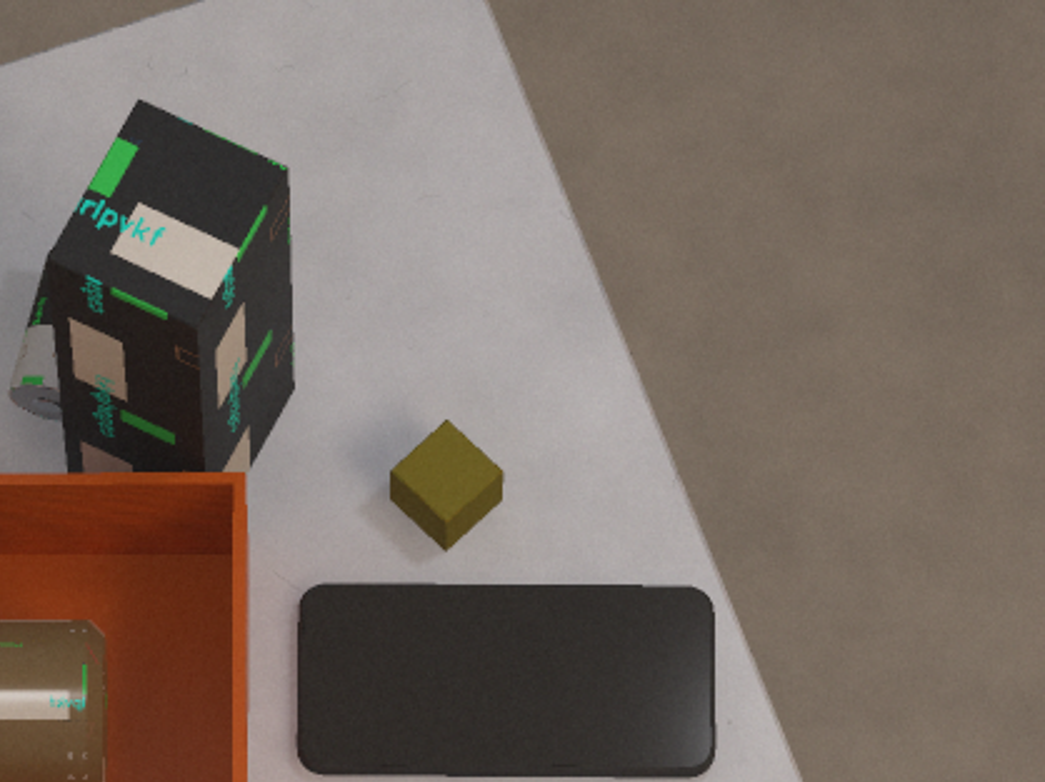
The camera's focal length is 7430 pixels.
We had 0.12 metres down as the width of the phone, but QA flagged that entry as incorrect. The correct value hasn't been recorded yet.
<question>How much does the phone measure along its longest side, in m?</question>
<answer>0.16 metres.</answer>
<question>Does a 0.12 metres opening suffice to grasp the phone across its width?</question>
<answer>Yes.</answer>
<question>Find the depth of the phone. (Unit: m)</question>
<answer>2.85 metres.</answer>
